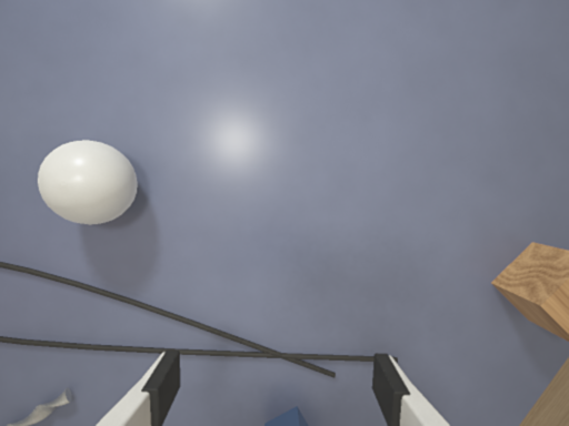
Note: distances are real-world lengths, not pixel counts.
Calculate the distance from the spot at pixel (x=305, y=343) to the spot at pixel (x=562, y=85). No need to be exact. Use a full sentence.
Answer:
From the spot at pixel (x=305, y=343) to the spot at pixel (x=562, y=85) it is 12 inches.
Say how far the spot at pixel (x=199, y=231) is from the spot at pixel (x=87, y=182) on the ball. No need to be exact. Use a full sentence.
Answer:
The straight-line distance between the spot at pixel (x=87, y=182) on the ball and the spot at pixel (x=199, y=231) is 3 inches.
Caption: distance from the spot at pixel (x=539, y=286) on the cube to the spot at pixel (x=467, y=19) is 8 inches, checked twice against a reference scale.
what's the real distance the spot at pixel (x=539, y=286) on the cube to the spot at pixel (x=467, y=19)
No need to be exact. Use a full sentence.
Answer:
The spot at pixel (x=539, y=286) on the cube and the spot at pixel (x=467, y=19) are 8 inches apart.
